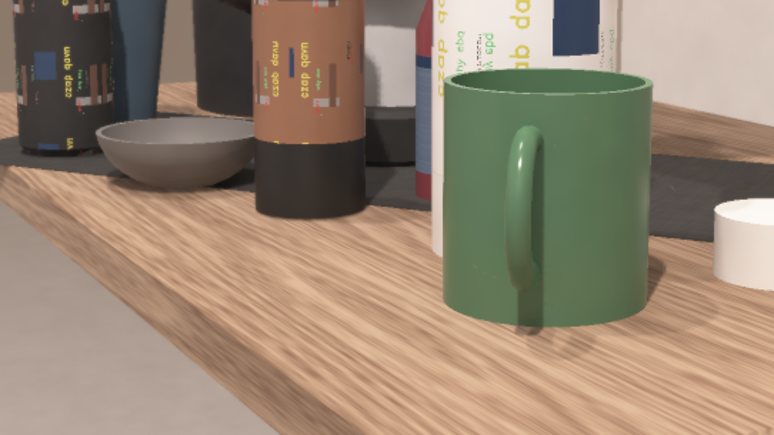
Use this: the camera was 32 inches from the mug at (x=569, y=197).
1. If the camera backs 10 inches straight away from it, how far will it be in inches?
42 inches.
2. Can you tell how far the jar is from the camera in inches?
Approximately 50.8 inches.
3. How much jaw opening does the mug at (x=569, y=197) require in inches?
Approximately 4.5 inches.
